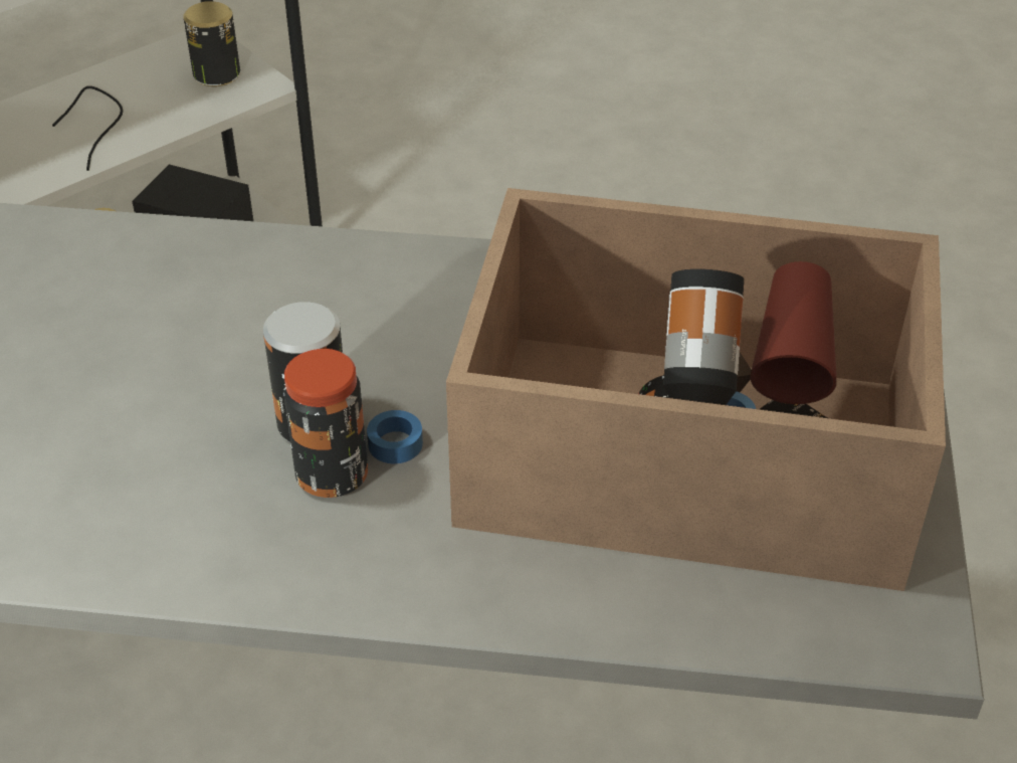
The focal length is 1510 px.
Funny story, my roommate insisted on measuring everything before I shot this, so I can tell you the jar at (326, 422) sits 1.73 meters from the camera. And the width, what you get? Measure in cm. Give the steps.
Depth = 173.0 cm, as given
Endpoints: (288, 426), (362, 419)
Span in pixels = √((362 − 288)² + (426 − 419)²) = 74 px
True span = depth × span in pixels ÷ focal length = 173.0 × 74 ÷ 1510 = 8.5 cm
